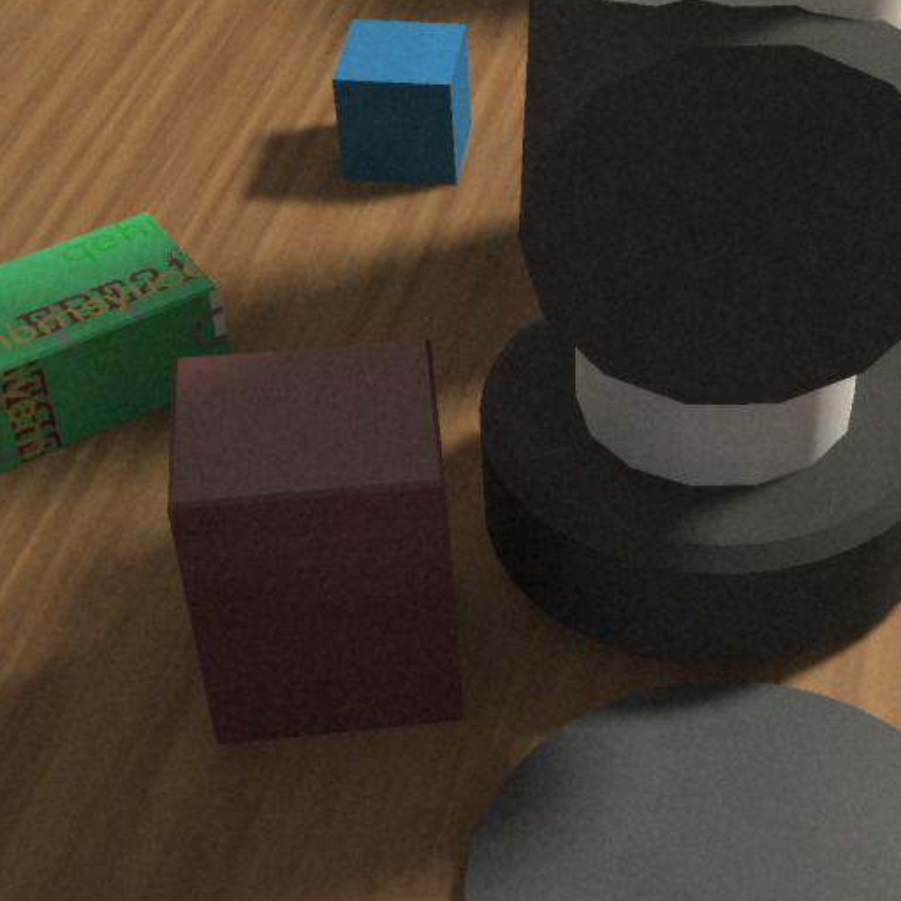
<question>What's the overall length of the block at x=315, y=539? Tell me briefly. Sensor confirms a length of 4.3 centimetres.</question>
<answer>4.3 centimetres.</answer>
